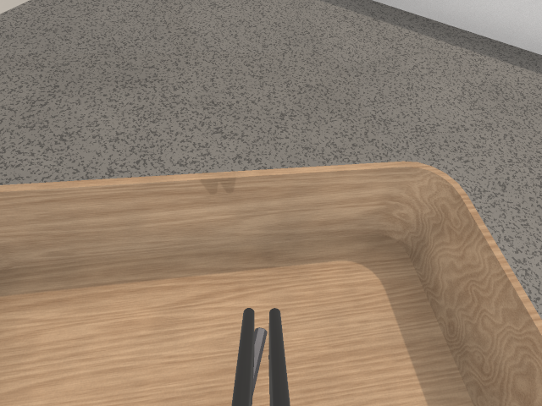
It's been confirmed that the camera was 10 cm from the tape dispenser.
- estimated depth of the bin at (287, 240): 24.3 cm
